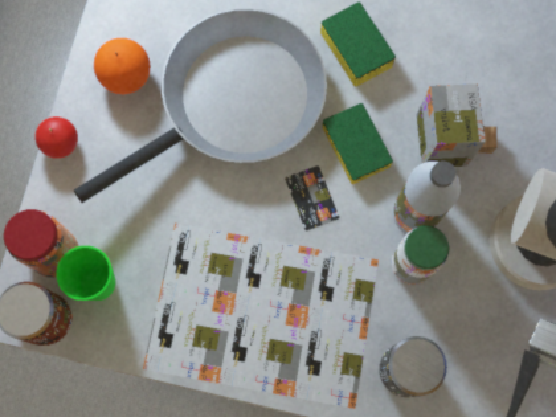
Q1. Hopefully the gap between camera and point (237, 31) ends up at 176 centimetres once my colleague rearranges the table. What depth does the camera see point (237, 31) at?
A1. 128.2 centimetres.

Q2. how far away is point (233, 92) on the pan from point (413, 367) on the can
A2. 48.6 centimetres.

